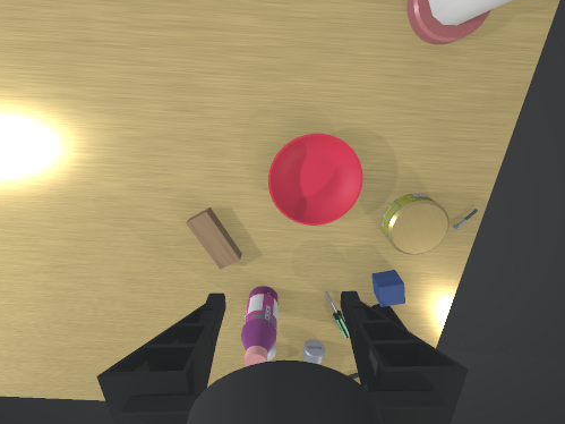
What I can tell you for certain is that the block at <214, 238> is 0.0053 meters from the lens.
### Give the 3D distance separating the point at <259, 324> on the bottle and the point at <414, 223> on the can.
approx. 0.256 meters

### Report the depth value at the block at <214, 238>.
That 0.0053 meters doesn't fit this picture. I'd estimate 0.393 meters.

